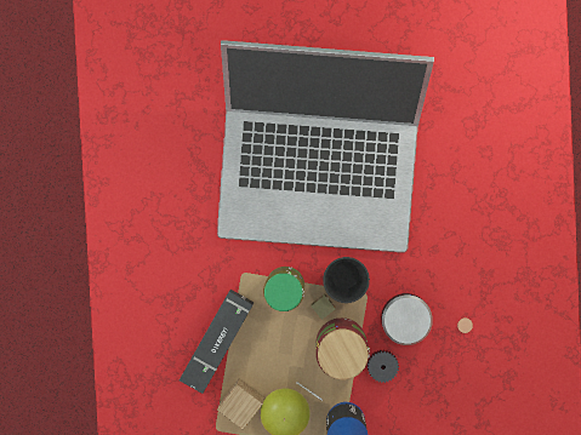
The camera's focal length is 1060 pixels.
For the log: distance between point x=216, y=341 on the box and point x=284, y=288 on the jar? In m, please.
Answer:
About 0.17 meters
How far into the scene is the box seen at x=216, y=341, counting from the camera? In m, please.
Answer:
About 1.78 meters
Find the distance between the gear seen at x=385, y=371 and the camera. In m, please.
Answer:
About 1.79 meters
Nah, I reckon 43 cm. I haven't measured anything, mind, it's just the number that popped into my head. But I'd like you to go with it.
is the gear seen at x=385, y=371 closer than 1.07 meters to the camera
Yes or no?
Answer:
No
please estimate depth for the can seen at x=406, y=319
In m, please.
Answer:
About 1.77 meters
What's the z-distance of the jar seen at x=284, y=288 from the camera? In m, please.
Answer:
About 1.7 meters
